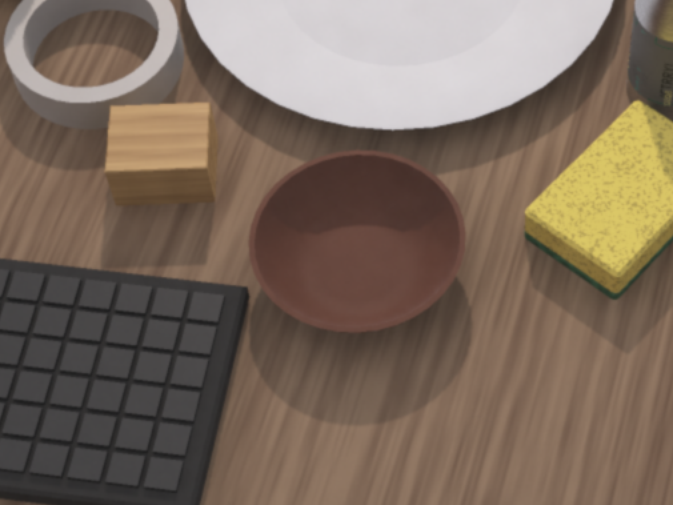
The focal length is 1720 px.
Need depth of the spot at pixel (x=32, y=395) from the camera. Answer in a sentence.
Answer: The camera depth at the spot at pixel (x=32, y=395) is 0.868 m.
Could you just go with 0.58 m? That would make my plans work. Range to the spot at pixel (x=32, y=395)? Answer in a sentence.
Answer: The range from the camera to the spot at pixel (x=32, y=395) is 0.868 m.
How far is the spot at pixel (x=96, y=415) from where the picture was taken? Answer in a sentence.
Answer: Relative to the camera, the spot at pixel (x=96, y=415) sits at a depth of 0.859 m.
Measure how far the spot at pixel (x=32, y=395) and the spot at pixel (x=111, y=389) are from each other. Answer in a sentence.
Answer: The spot at pixel (x=32, y=395) and the spot at pixel (x=111, y=389) are 0.039 m apart.
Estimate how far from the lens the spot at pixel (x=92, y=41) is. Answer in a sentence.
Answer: The z-distance from the camera to the spot at pixel (x=92, y=41) is 1.011 m.
